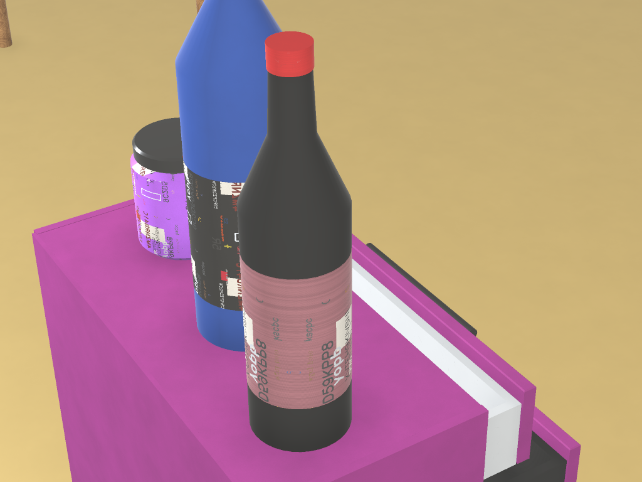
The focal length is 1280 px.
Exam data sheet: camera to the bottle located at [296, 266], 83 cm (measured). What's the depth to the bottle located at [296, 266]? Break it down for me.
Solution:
Distance ≈ 83.0 cm (your figure)
Answer: 83.0 cm
